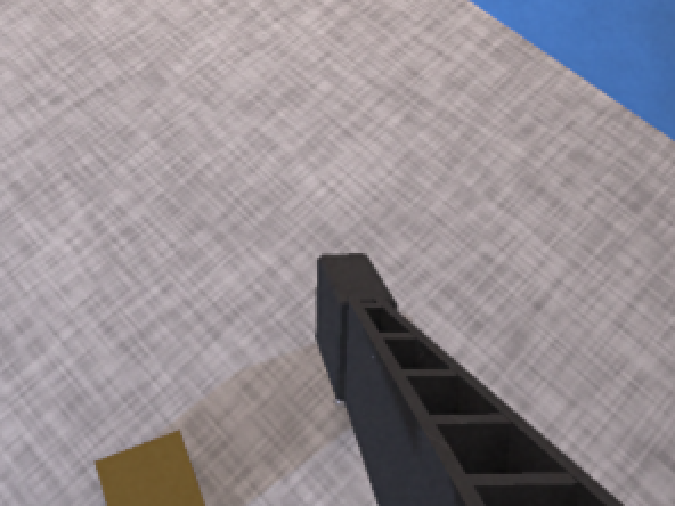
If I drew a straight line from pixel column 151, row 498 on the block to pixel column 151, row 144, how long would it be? roughly 19.5 centimeters
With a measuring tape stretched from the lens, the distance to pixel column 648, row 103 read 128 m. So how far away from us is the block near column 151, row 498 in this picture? roughly 32.6 centimeters
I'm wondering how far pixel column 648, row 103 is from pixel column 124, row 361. roughly 109.4 centimeters
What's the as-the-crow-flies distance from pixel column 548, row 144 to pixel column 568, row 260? roughly 7.1 centimeters
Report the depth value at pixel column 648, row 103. I think there's been a mix-up: it looks like 128 centimeters, not 128 m.
